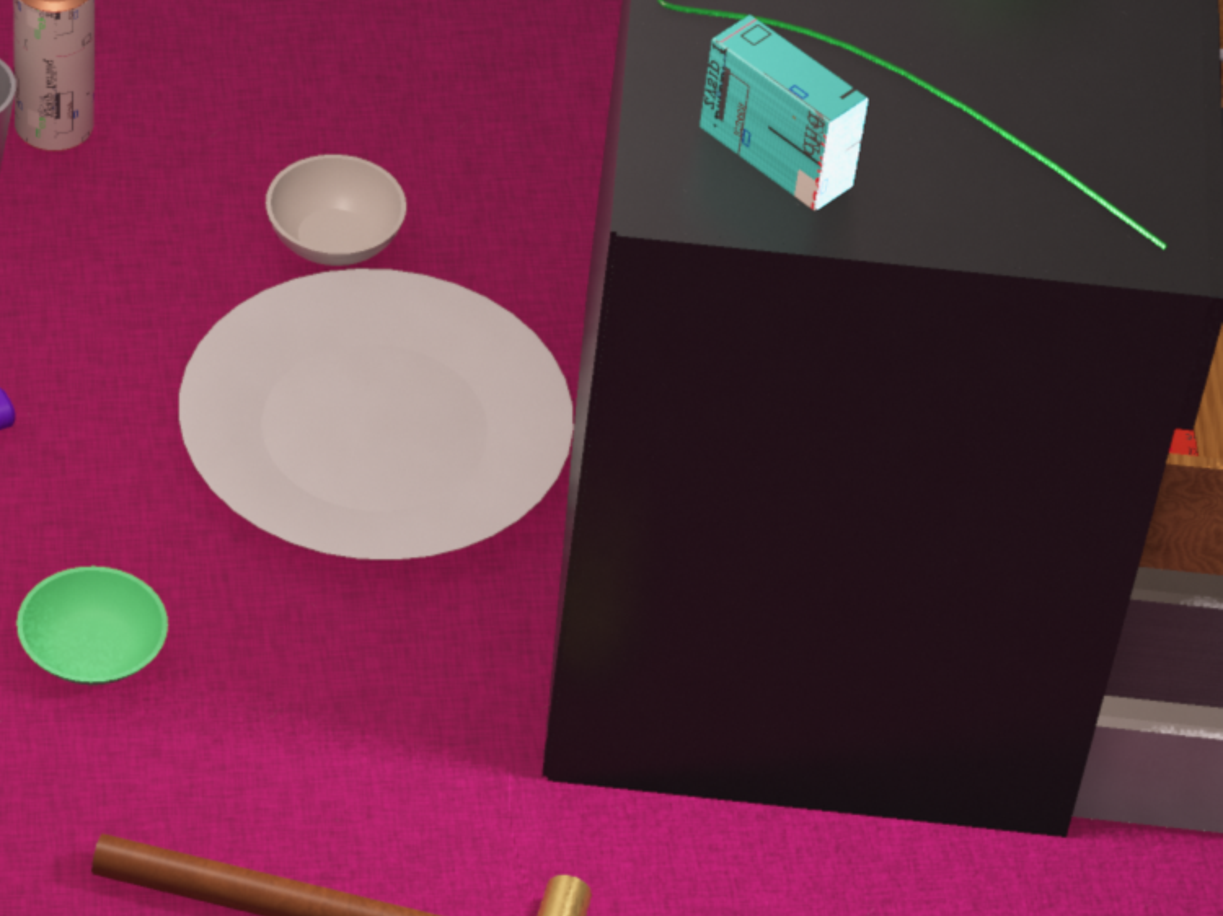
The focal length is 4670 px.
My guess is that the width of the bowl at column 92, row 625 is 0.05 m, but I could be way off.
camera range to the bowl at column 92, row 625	2.84 m
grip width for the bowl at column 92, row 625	0.09 m
